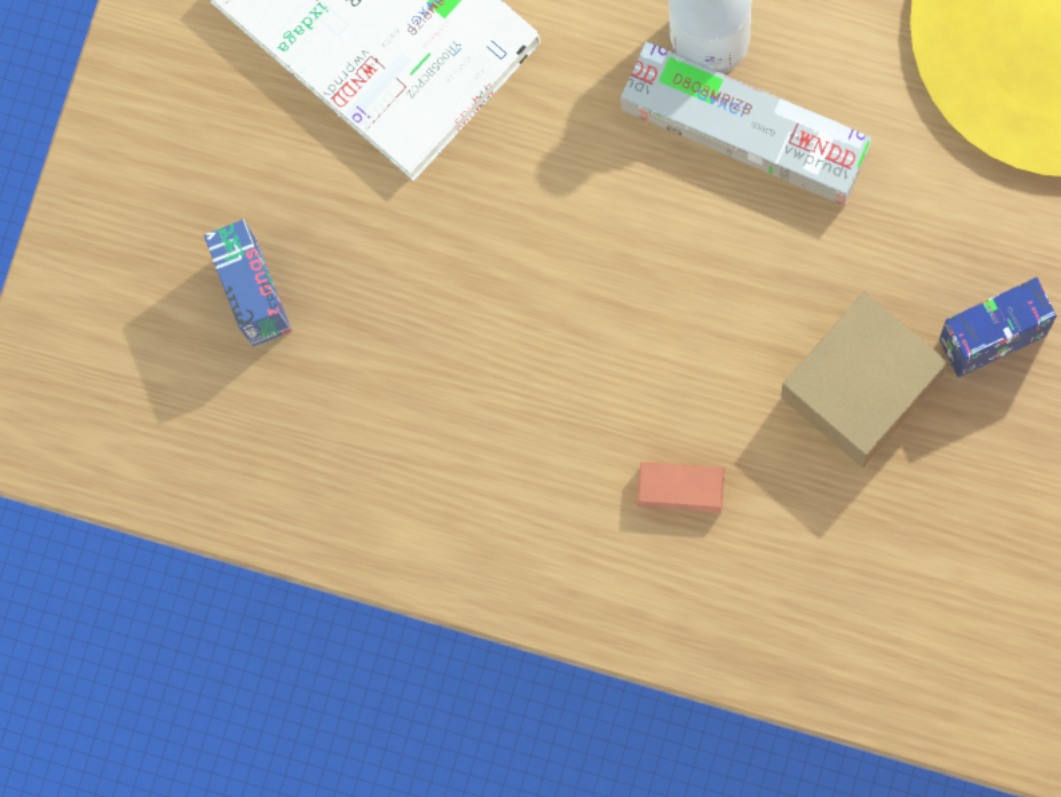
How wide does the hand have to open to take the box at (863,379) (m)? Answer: 0.09 meters
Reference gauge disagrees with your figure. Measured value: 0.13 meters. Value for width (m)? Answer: 0.13 meters
